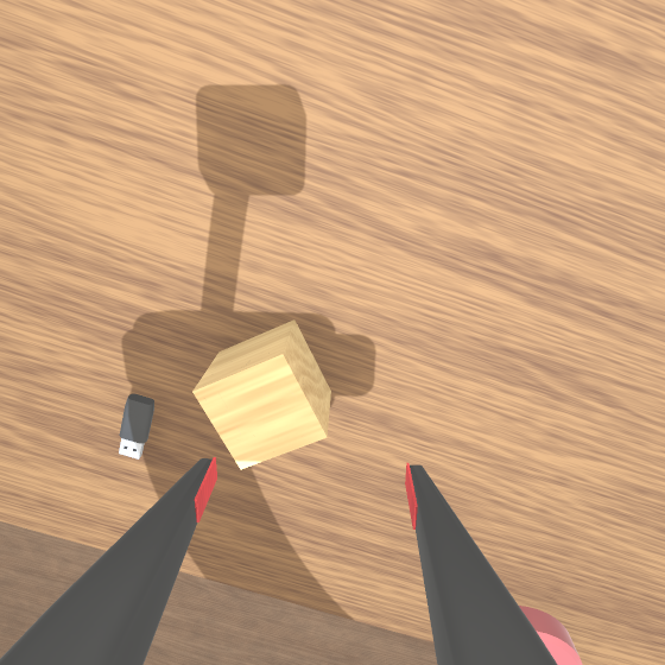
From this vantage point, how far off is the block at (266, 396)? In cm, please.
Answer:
21.2 cm.
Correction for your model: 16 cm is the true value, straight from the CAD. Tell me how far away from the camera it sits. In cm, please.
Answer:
16 cm.
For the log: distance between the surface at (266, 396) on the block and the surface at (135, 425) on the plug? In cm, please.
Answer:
7.4 cm.
